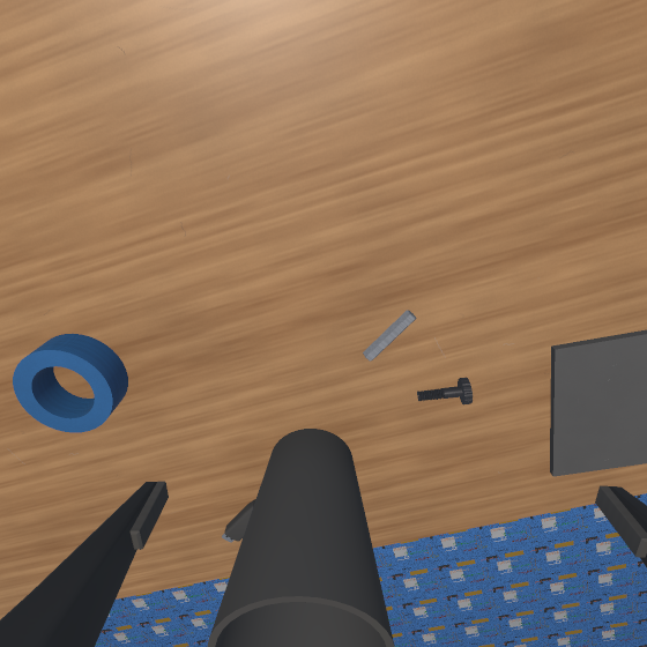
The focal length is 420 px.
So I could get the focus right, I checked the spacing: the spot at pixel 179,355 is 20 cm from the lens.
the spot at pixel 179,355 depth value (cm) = 20
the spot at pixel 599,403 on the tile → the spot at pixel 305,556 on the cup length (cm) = 15.7
